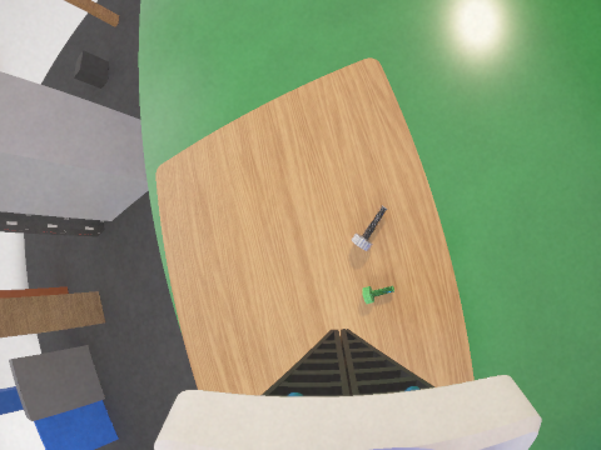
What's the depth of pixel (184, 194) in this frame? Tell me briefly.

I'd estimate 0.293 m.

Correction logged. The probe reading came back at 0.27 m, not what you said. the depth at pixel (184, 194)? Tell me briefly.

According to the information above, 0.27 m.

